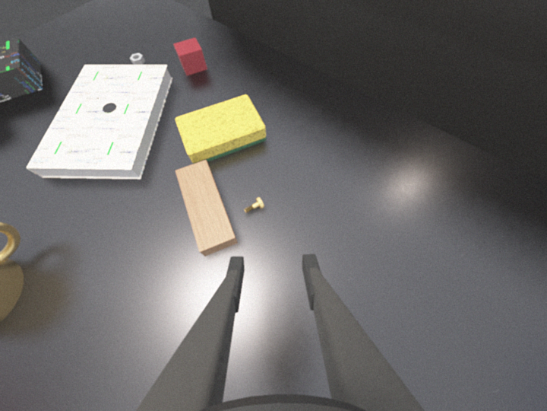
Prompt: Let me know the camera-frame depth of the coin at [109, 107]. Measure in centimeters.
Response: Looks like 35.6 cm.

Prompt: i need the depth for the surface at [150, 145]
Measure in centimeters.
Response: Its depth is about 35.5 cm.

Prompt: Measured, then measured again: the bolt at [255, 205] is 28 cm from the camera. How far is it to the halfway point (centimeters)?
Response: That comes to 14 cm.

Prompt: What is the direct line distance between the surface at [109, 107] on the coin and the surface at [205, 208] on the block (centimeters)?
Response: Straight line: 21.6 cm.

